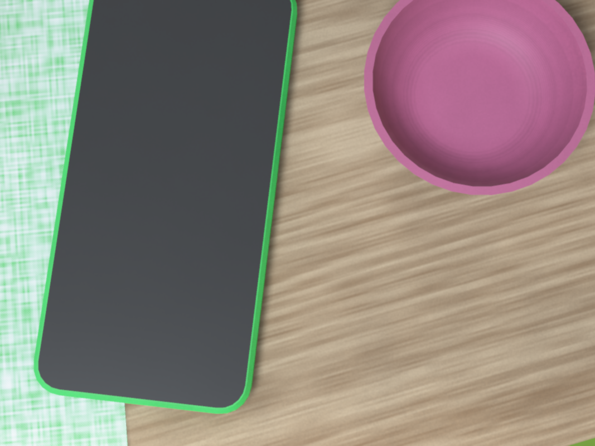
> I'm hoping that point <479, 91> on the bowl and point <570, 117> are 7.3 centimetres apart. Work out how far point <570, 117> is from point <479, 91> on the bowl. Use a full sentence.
The segment joining point <479, 91> on the bowl and point <570, 117> has a length of 3.5 centimetres.
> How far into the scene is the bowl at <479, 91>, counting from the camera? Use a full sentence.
The camera depth at the bowl at <479, 91> is 41.7 centimetres.
